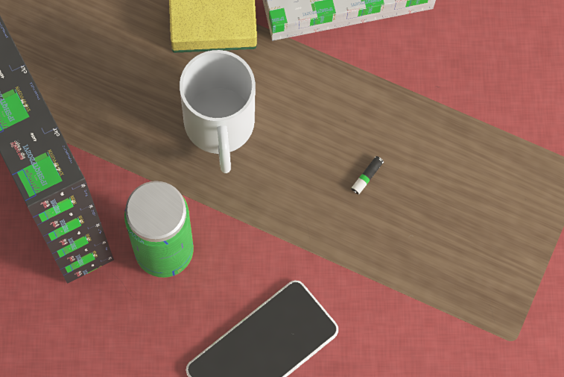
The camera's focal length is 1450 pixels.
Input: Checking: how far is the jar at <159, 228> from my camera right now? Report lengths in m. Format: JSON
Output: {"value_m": 1.33}
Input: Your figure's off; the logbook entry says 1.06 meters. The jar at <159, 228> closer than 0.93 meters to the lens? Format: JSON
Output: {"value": false}
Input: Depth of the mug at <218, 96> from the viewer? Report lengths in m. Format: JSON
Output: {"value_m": 1.22}
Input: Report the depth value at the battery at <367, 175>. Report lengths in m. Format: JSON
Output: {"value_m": 1.19}
